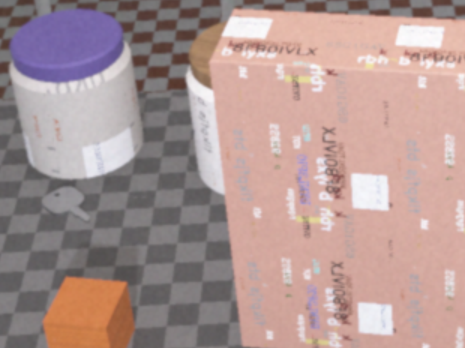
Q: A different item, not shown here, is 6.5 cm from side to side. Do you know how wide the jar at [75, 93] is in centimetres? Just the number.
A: 8
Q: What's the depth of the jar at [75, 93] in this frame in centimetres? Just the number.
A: 88
